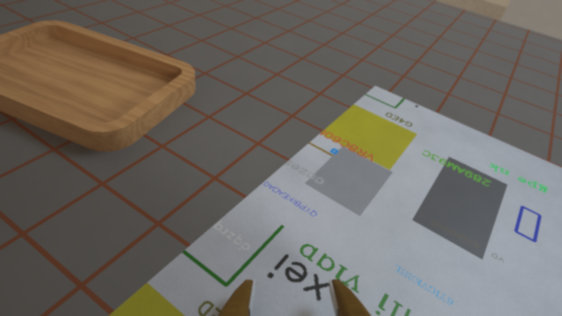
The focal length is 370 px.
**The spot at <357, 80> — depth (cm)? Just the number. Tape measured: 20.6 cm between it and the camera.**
20.6

